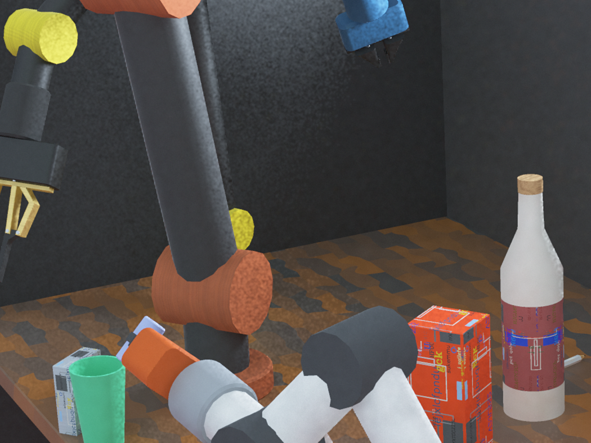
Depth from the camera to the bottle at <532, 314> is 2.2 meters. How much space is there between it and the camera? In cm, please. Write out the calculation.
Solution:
Depth = 220.0 cm, as given
Answer: 220.0 cm
